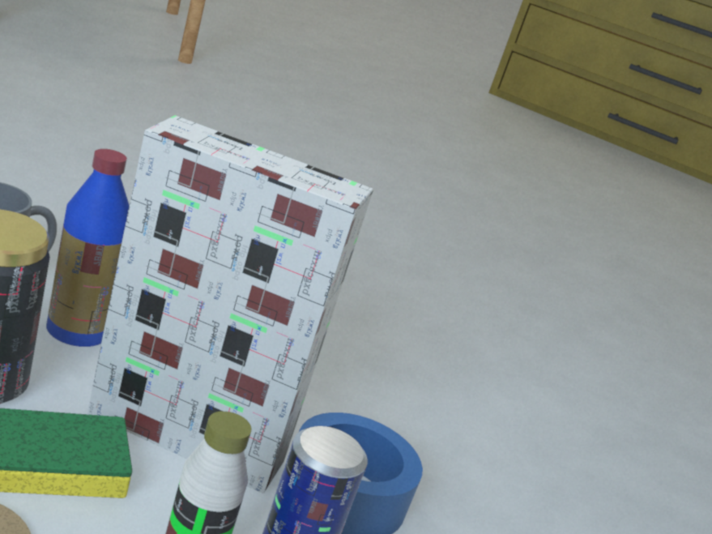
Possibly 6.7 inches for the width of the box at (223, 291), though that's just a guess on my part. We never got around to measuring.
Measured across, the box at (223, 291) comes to 6.9 inches.
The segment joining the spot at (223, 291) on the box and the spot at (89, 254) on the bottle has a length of 7.5 inches.
